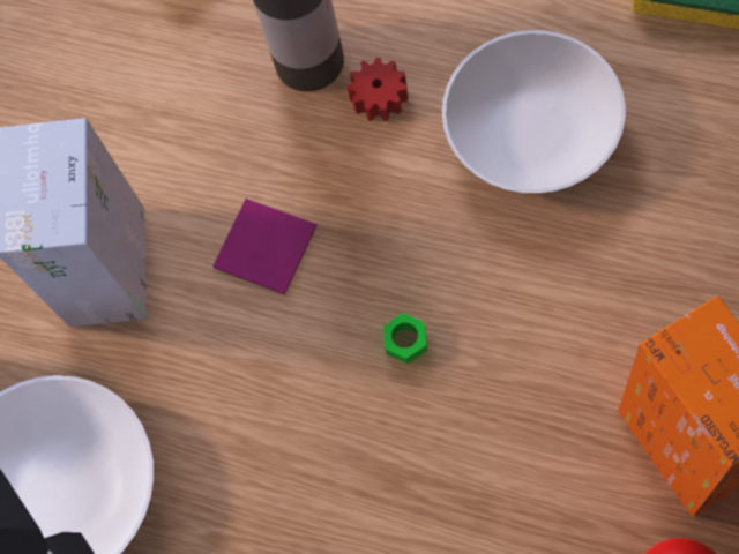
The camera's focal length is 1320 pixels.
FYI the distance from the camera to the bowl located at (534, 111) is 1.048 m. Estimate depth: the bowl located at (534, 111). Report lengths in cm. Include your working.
Depth = 104.8 cm, as given
There's nothing to calculate: the depth is 104.8 cm.
